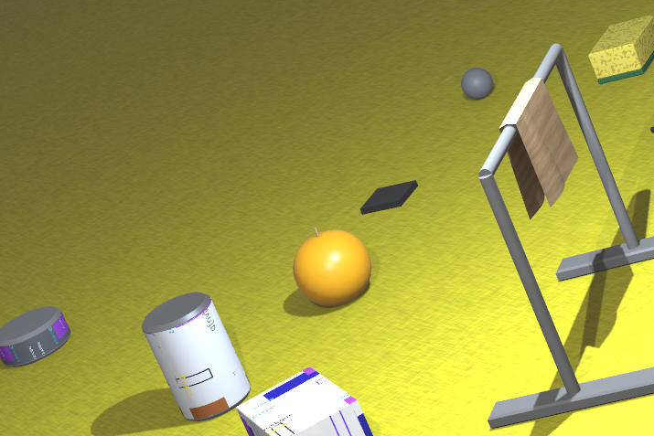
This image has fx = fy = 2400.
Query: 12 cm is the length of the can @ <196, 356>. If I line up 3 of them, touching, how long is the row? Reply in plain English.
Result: Going by the figure you gave, it's 36 cm.
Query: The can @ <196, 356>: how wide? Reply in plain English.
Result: 7 cm wide.
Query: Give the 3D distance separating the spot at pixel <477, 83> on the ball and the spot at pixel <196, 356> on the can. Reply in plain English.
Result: 71 cm
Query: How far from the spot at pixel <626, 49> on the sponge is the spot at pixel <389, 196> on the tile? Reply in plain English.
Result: 32 cm
